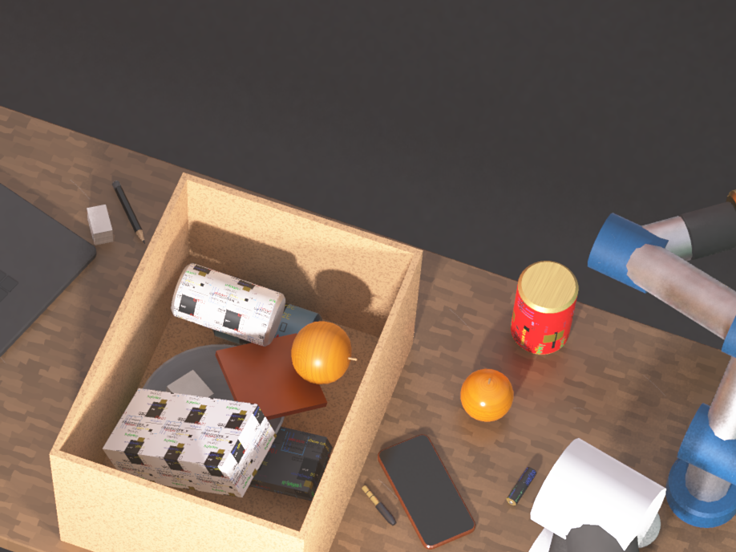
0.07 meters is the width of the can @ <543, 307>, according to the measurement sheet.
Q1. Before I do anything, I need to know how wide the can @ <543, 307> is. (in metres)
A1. 0.07

